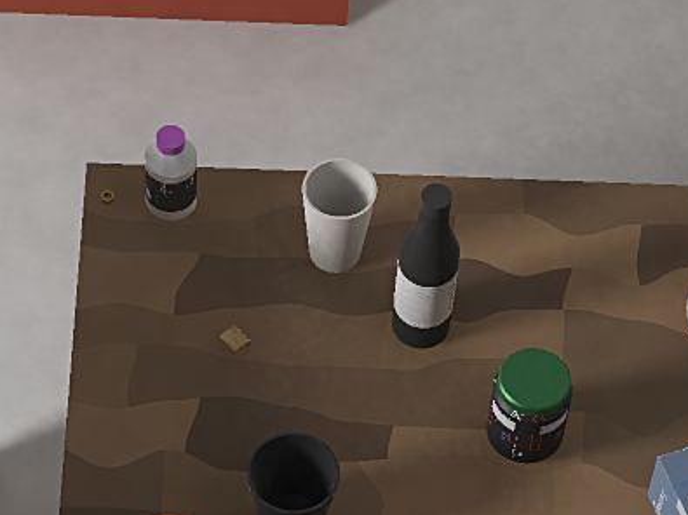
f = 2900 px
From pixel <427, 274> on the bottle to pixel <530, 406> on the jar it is 0.17 m.
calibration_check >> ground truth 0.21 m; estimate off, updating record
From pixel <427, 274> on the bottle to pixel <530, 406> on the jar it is 0.21 m.
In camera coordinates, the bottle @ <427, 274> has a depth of 3.59 m.
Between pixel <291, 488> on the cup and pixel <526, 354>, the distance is 0.34 m.
